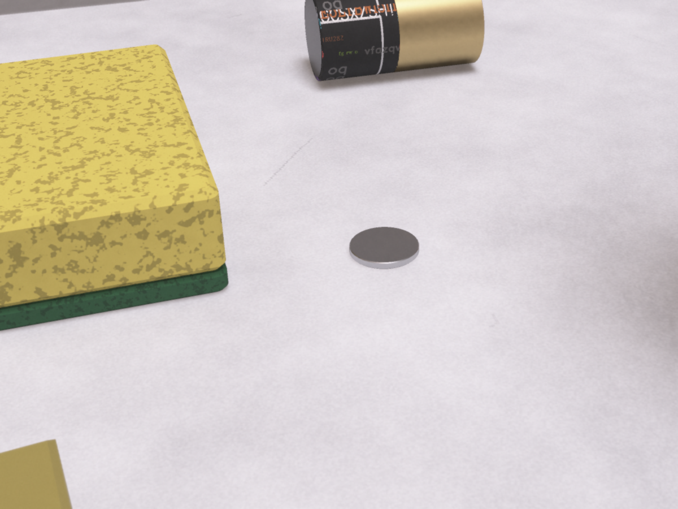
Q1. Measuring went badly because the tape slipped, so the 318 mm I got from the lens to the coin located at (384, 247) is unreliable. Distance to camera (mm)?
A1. Somewhere near 268 mm.

